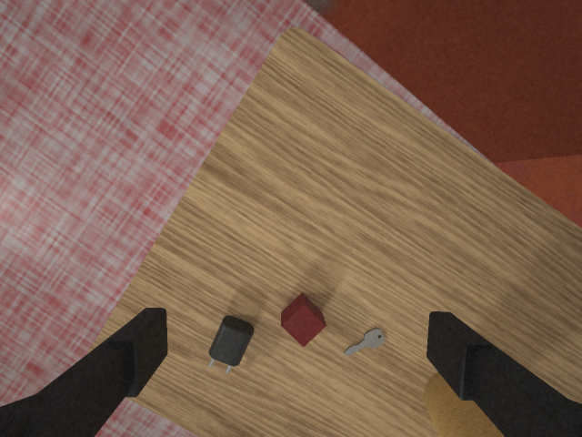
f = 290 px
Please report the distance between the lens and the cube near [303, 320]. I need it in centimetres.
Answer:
28.2cm
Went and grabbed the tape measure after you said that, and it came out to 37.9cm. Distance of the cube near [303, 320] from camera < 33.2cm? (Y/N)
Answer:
N
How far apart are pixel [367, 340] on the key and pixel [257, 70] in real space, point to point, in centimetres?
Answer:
40.8cm
